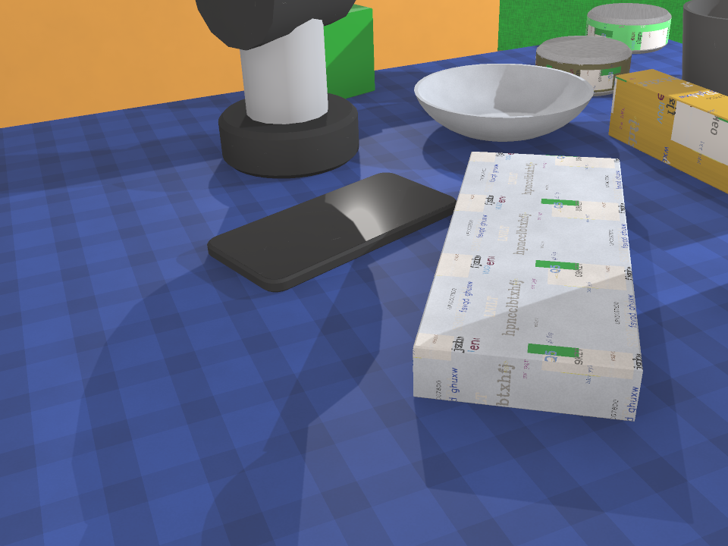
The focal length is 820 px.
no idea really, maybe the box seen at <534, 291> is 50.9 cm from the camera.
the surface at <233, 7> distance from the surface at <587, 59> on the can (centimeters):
32.8
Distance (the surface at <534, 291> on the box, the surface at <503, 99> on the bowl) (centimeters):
35.3
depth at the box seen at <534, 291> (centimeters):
39.6
